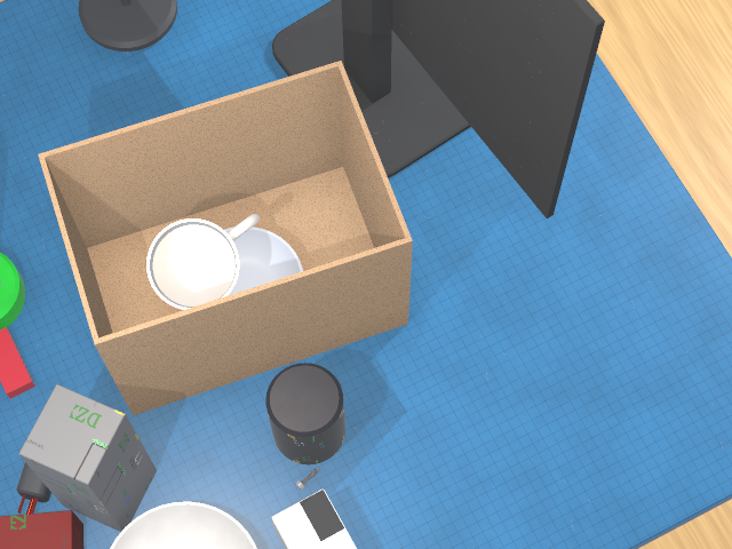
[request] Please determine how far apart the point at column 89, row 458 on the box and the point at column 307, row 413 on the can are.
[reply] 22 centimeters.
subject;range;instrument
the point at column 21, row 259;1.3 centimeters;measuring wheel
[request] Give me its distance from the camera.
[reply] About 158 centimeters, going by the photo. Is 1.3 centimeters a typo?
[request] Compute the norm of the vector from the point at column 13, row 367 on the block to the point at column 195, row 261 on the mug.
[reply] 22 centimeters.
